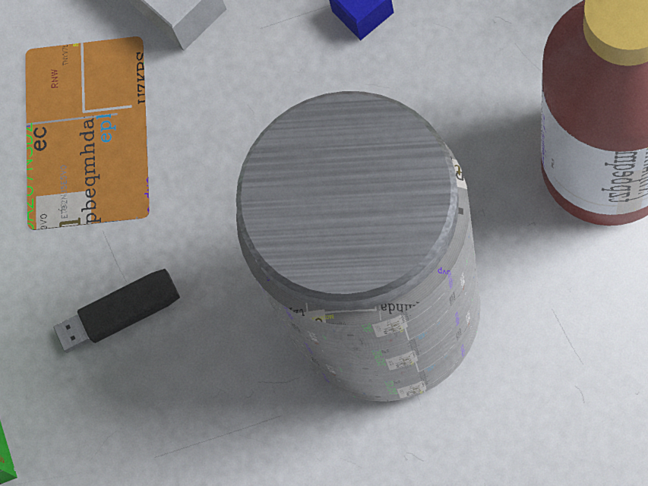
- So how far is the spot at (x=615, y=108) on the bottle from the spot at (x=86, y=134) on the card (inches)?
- The spot at (x=615, y=108) on the bottle and the spot at (x=86, y=134) on the card are 9.9 inches apart.
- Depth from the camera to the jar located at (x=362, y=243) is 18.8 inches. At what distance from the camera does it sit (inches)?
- The camera sees the jar located at (x=362, y=243) at a depth of 18.8 inches.
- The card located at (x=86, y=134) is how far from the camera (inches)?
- Along the camera's viewing axis, the card located at (x=86, y=134) is 25.8 inches out.
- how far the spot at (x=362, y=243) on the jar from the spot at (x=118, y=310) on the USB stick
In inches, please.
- From the spot at (x=362, y=243) on the jar to the spot at (x=118, y=310) on the USB stick it is 6.8 inches.
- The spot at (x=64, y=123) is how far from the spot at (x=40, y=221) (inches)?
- The spot at (x=40, y=221) and the spot at (x=64, y=123) are 1.7 inches apart.
